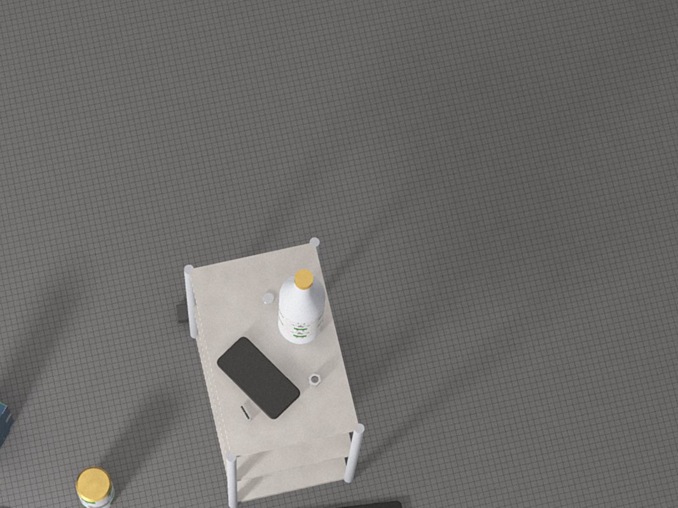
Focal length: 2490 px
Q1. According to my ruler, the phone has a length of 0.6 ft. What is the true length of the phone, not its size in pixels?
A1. 0.6 ft

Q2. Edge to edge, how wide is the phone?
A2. 0.3 ft

